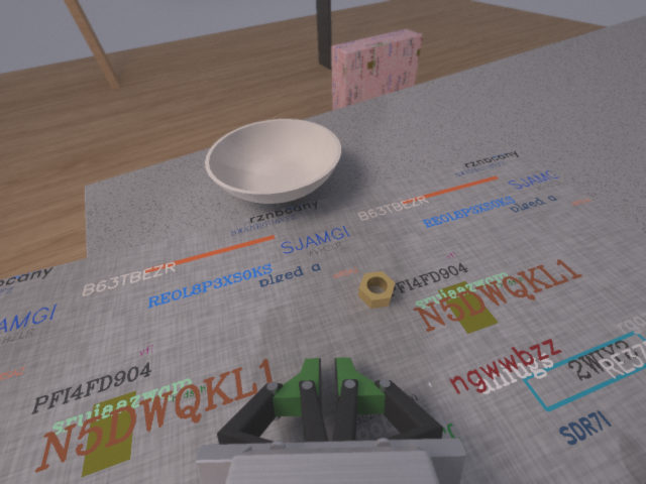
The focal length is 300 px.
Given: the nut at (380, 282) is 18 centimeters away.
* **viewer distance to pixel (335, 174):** 26.2 centimeters
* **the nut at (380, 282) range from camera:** 18 centimeters
